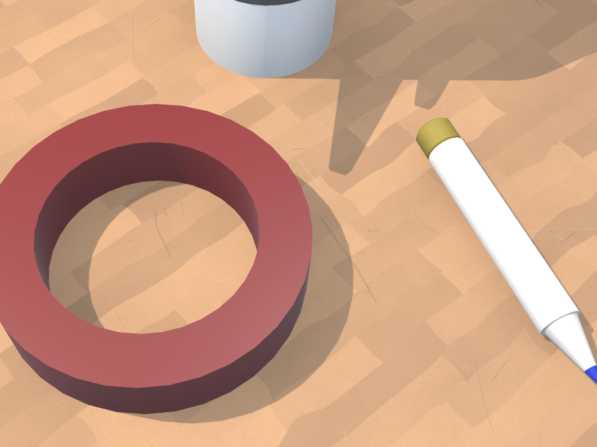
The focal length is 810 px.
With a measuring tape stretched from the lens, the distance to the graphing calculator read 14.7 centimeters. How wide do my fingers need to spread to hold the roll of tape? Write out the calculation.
Depth ≈ 27.0 cm
Endpoints: (12, 342), (291, 170)
Apparent size = √((291 − 12)² + (342 − 170)²) = 328 px
True size = depth × apparent size / focal length = 27.0 × 328 / 810 = 10.9 cm
